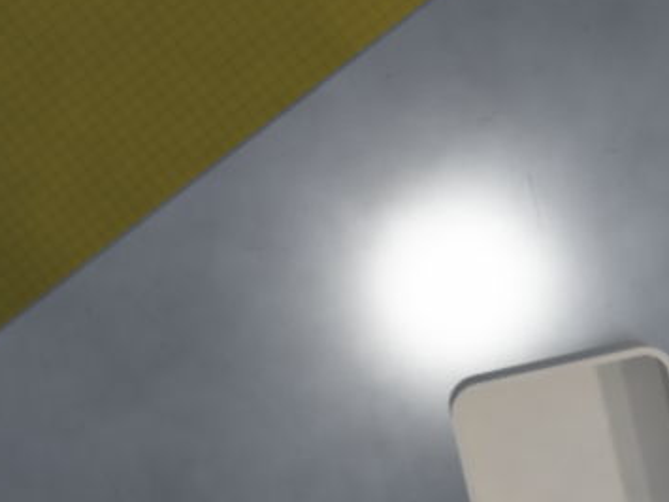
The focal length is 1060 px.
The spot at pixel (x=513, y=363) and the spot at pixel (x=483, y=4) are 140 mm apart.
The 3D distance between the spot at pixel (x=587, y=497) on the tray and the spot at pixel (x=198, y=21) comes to 871 mm.
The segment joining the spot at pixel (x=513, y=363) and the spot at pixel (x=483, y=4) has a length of 140 mm.
